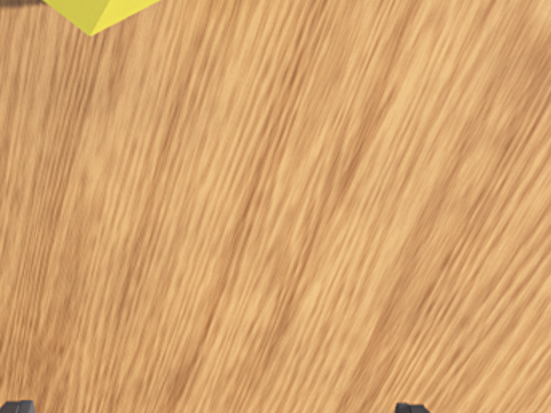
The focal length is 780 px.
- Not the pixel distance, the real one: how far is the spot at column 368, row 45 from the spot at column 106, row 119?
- Approximately 120 mm.
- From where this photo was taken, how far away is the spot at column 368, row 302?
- Its depth is about 357 mm.
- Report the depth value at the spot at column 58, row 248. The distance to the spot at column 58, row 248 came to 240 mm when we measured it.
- The answer is 240 mm.
